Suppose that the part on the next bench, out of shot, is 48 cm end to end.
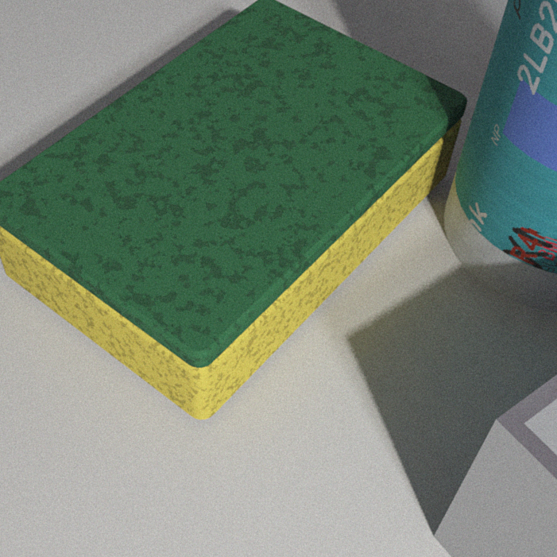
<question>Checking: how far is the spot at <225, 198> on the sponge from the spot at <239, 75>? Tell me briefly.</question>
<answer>Around 4.5 cm.</answer>
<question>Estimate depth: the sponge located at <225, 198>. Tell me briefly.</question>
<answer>Roughly 20.2 cm.</answer>
